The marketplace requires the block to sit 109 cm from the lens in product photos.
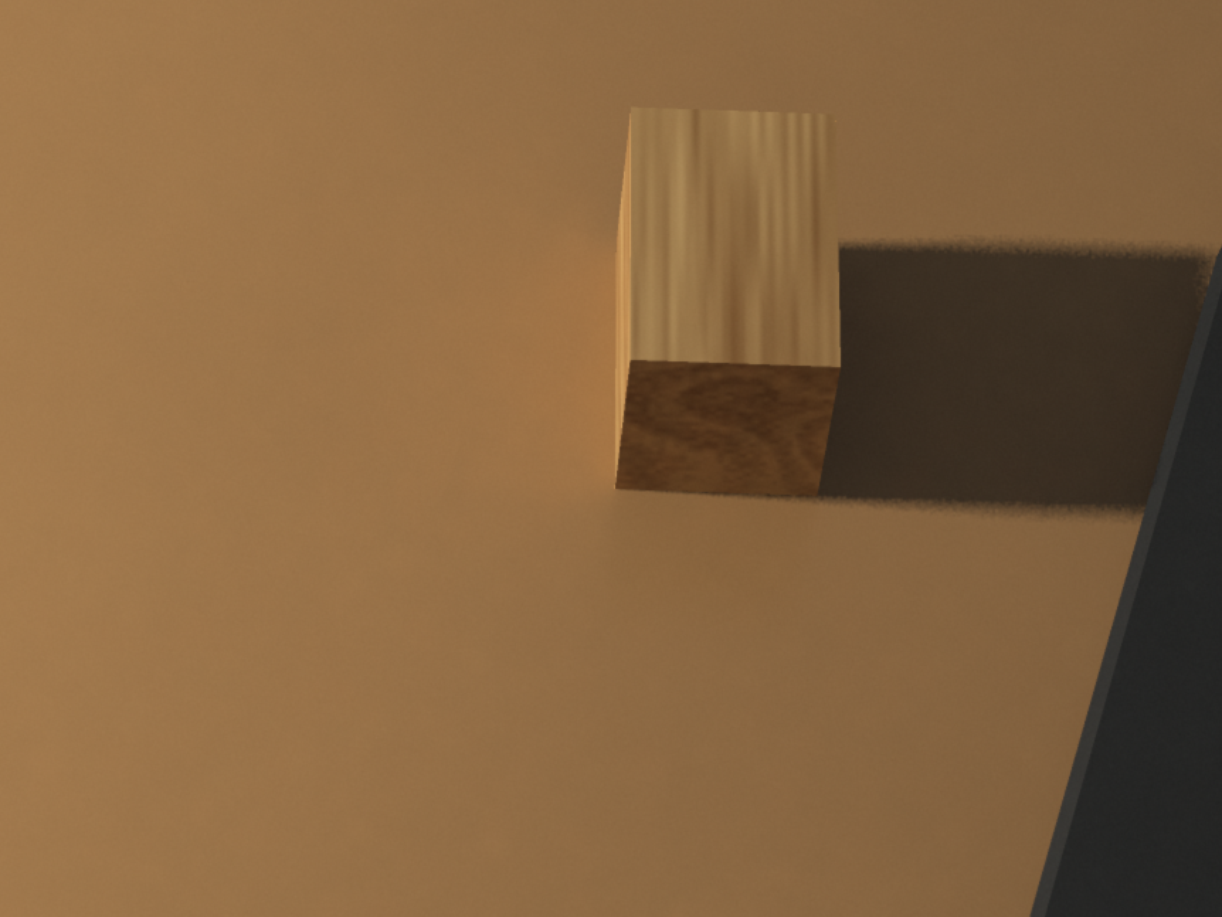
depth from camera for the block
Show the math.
Physical size ≈ 5.6 cm
Opposite edges: (725, 492), (732, 111)
Size in pixels = sqrt((732 - 725)^2 + (492 - 111)^2) = 381 px
Focal length ≈ 5420 px
Distance from the camera = focal length * physical size / size in pixels = 5420 * 5.6 / 381 = 79.7 cm
